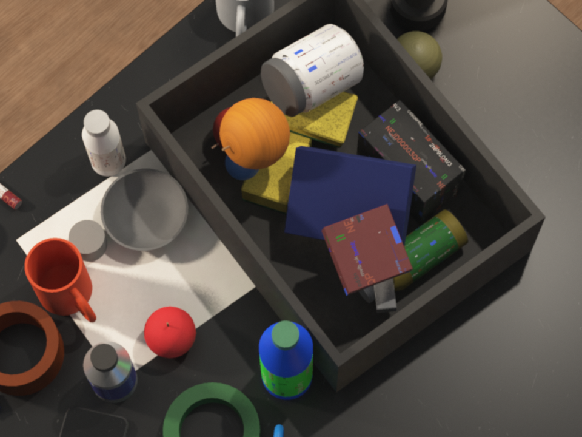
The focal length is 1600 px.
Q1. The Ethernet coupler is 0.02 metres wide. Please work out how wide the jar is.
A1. 0.08 metres

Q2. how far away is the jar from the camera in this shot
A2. 1.89 metres

